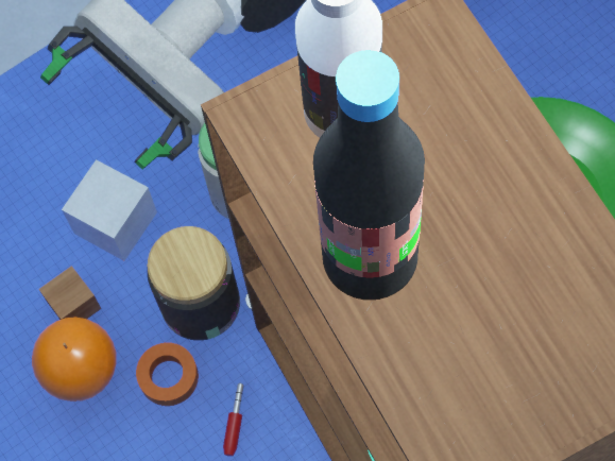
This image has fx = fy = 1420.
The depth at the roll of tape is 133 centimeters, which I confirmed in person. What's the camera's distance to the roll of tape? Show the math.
Distance ≈ 133.0 cm (given)
There's nothing to calculate: the depth is 133.0 cm.
